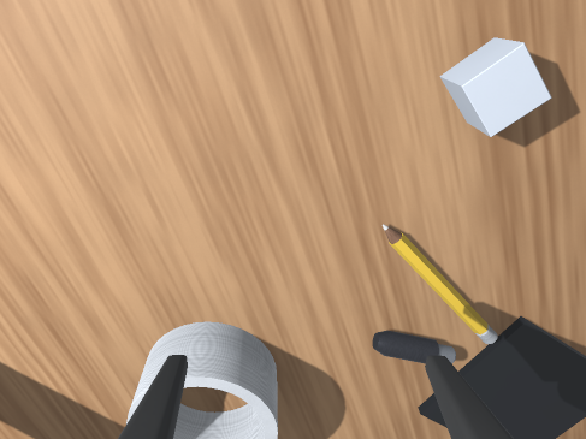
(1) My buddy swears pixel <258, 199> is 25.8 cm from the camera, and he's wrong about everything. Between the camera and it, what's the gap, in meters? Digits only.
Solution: 0.255
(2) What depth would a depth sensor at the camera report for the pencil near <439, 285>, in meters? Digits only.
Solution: 0.275
